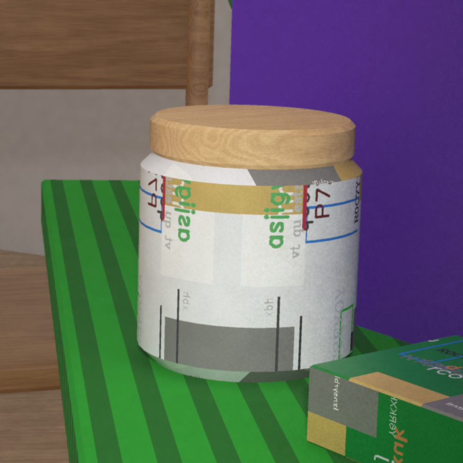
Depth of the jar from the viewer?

22.7 inches

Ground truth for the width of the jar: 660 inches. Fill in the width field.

About 3.4 inches, going by the photo. Is 660 inches a typo?

